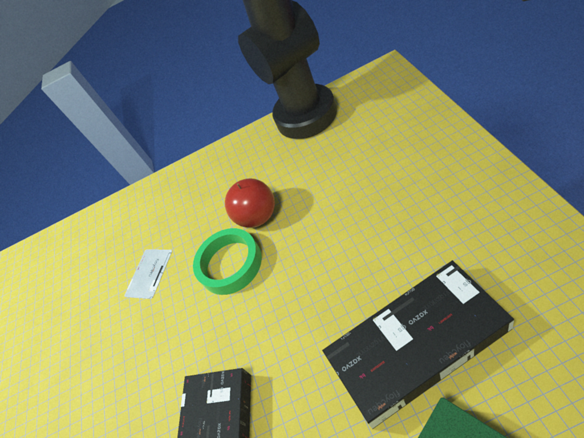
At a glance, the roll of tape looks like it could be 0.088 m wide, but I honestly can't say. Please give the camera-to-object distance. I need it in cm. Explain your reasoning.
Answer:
Actual size: about 9.6 cm
Edges: (203, 285), (251, 237)
Size in the image = sqrt((251 - 203)^2 + (285 - 237)^2) = 68 px
Focal length: about 440 px
Depth = focal length * actual size / size in the image = 440 * 9.6 / 68 = 62.1 cm
